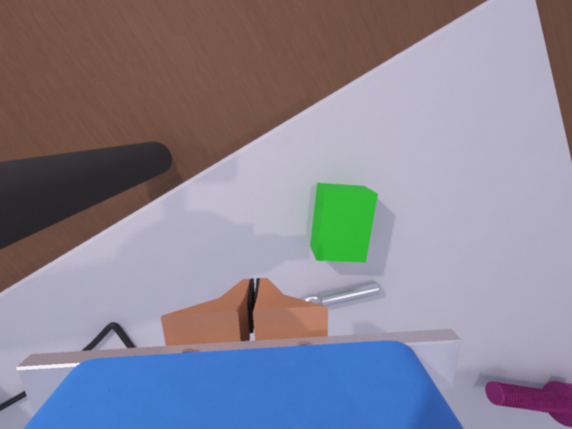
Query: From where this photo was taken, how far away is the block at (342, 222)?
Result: It's roughly 19.4cm from the lens.
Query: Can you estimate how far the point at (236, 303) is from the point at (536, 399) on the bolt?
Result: Roughly 33.4cm in a straight line.
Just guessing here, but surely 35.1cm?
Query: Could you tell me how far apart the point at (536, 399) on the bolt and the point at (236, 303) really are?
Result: Straight line: 33.4cm.
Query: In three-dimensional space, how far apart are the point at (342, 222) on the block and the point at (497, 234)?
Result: About 14.6cm.
